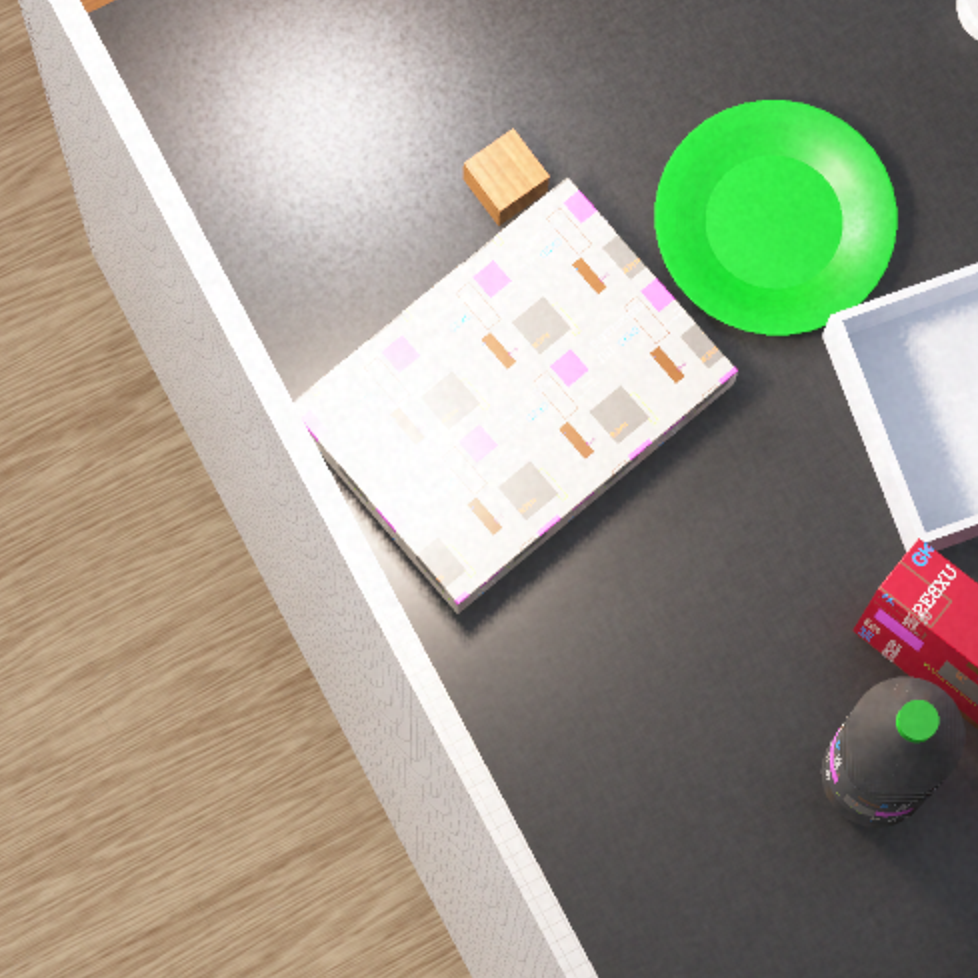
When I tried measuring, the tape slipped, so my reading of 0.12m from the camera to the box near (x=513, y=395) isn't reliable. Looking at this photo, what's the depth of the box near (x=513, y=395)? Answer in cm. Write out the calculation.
Real size ≈ 30.0 cm
Edges: (371, 511), (652, 276)
Size in pixels = √((652 − 371)² + (511 − 276)²) = 366 px
Focal length ≈ 4440 px
Distance from the camera = focal length × real size / size in pixels = 4440 × 30.0 / 366 = 363.9 cm
